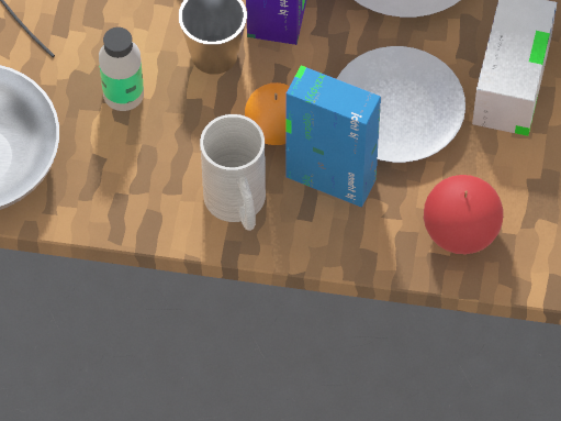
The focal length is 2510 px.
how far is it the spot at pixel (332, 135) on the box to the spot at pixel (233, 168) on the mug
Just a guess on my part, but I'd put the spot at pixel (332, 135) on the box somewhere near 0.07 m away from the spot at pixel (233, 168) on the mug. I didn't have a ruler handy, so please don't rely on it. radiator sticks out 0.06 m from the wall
I'd say 0.11 m.
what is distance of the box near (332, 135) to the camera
About 2.53 m.
